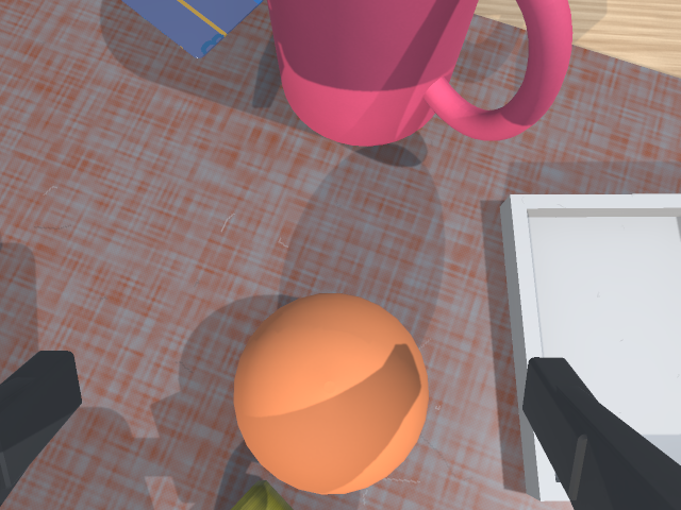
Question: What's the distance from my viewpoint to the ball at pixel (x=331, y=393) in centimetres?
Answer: 12.5

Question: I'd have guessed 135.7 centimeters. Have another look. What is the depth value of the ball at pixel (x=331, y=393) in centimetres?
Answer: 12.5

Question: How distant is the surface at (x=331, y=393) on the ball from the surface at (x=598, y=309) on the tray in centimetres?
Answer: 11.3

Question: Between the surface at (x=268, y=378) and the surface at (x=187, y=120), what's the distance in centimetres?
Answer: 12.3

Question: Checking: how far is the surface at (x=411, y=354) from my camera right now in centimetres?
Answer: 14

